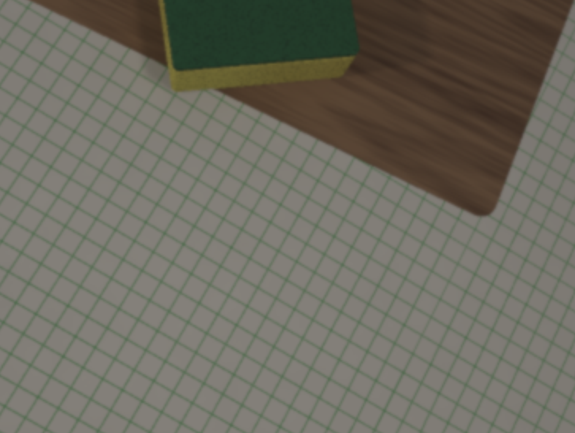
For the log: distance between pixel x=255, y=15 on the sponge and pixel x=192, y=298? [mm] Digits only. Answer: 164
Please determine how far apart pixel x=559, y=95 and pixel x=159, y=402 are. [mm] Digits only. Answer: 318
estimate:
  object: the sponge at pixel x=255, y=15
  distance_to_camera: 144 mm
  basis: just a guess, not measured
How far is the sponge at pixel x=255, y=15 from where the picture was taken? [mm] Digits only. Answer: 409
